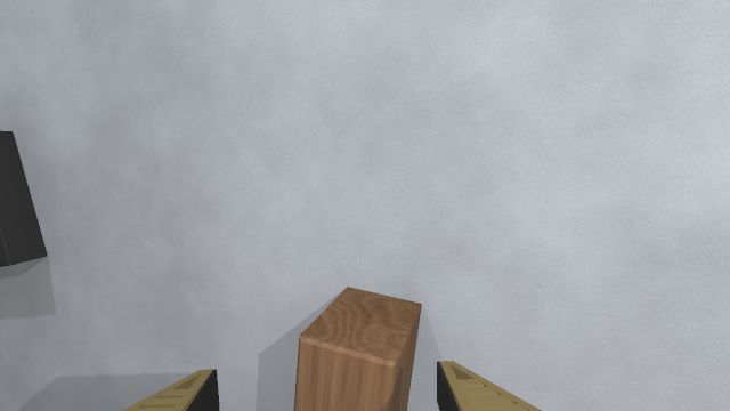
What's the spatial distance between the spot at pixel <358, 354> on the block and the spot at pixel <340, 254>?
A straight line from the spot at pixel <358, 354> on the block to the spot at pixel <340, 254> would be 5.9 cm long.

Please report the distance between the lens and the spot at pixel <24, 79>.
The camera sees the spot at pixel <24, 79> at a depth of 22.2 cm.

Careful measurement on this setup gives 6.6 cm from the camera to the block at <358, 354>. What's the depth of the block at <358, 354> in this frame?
The depth at the block at <358, 354> is 6.6 cm.

